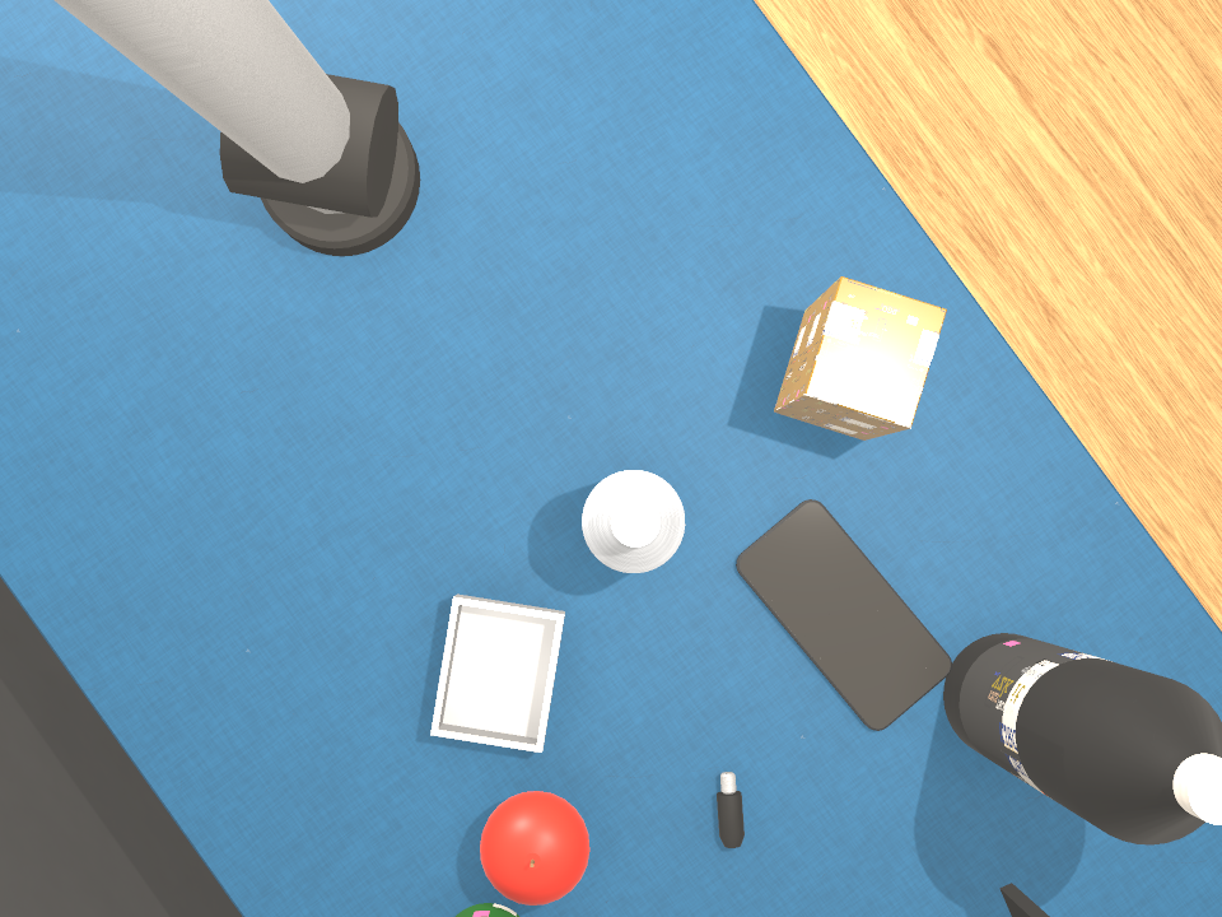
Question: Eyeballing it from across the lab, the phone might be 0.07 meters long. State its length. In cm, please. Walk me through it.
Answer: Depth ≈ 89.8 cm
Endpoints: (772, 528), (916, 701)
Size in pixels = √((916 − 772)² + (701 − 528)²) = 225 px
Focal length ≈ 1290 px
Actual size = depth × size in pixels / focal length = 89.8 × 225 / 1290 = 15.7 cm
